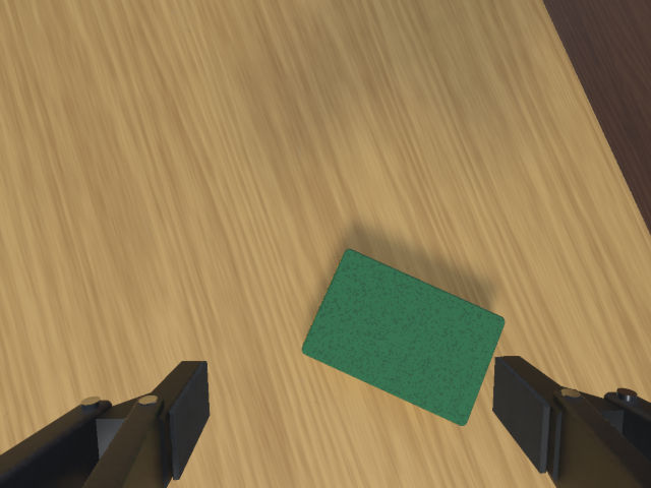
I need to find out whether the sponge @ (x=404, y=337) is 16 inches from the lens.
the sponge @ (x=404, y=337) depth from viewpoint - 10 inches.
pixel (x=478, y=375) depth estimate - 10 inches.
